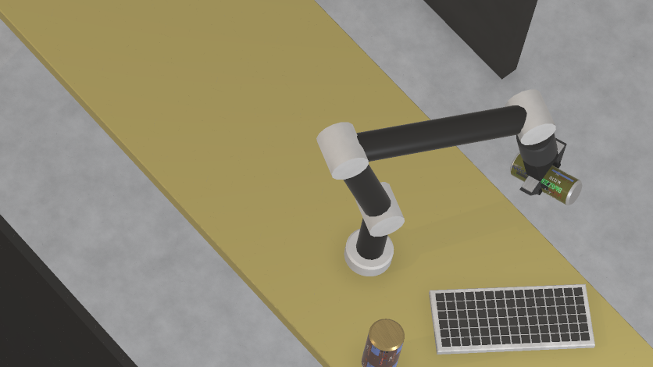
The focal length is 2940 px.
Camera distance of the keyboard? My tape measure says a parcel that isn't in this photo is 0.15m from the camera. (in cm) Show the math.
Physical span ~ 30.0 cm
Endpoints: (433, 322), (590, 315)
Span in the image = sqrt((590 - 433)**2 + (322 - 315)**2) = 157 px
Depth = focal length * physical span / span in the image = 2940 * 30.0 / 157 = 561.8 cm
